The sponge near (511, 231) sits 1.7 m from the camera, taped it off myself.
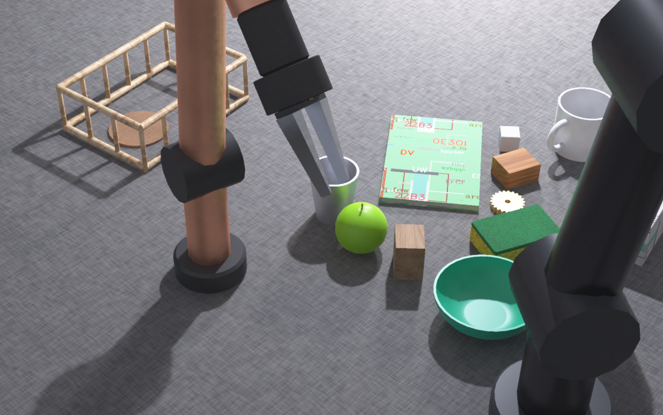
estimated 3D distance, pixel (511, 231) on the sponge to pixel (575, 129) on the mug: 0.27 m
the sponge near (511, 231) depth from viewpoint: 1.7 m
